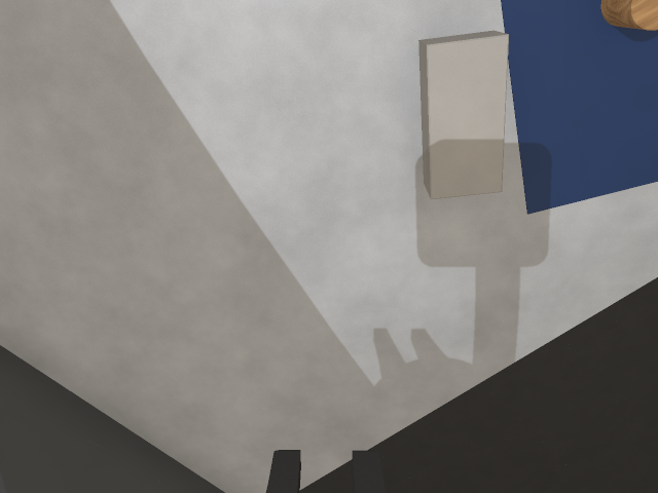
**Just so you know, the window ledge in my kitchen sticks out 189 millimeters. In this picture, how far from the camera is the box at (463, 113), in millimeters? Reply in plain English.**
The depth of the box at (463, 113) is 301 millimeters.

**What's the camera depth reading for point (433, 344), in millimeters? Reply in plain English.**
The camera sees point (433, 344) at a depth of 427 millimeters.

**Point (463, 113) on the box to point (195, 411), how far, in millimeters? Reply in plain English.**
Straight-line distance, point (463, 113) on the box to point (195, 411): 363 millimeters.

